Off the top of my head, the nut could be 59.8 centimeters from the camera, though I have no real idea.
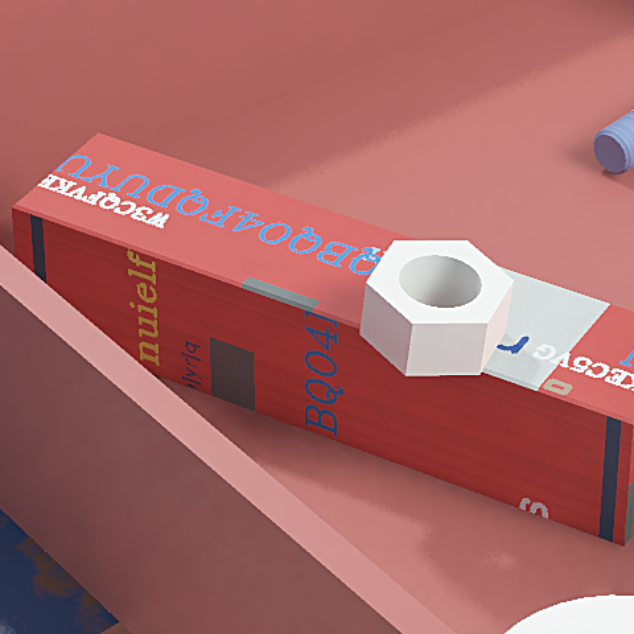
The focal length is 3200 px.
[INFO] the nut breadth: 3.6 centimeters
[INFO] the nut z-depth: 77.7 centimeters
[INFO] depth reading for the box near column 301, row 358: 81.8 centimeters
